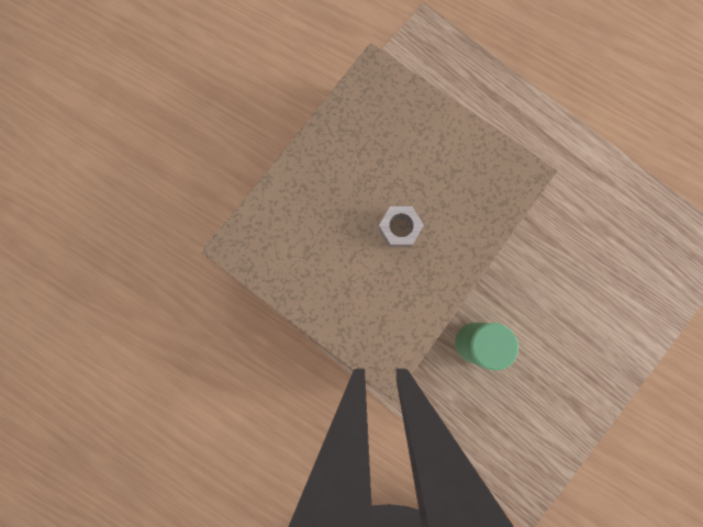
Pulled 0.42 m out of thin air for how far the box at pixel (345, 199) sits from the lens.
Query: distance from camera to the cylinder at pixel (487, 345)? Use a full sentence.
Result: The depth at the cylinder at pixel (487, 345) is 0.311 m.
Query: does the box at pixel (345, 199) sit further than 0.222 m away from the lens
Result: yes
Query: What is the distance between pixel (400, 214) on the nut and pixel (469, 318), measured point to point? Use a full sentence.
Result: The straight-line distance between pixel (400, 214) on the nut and pixel (469, 318) is 0.128 m.
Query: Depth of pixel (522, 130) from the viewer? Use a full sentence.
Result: Pixel (522, 130) sits 0.388 m from the camera.
